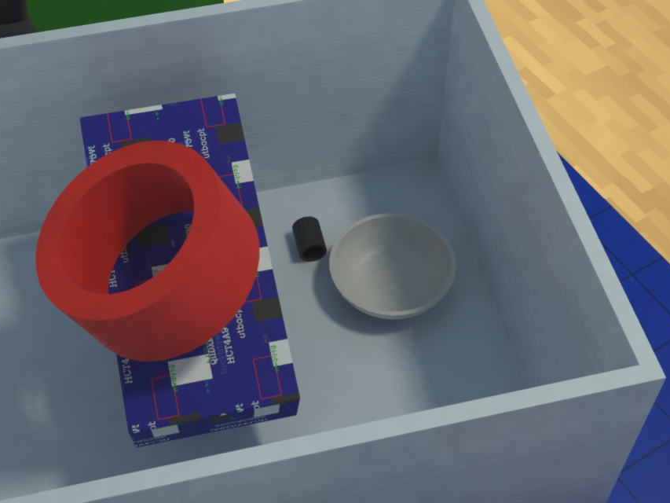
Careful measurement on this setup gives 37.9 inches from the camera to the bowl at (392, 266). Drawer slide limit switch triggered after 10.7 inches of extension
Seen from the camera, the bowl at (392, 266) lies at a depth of 37.9 inches.
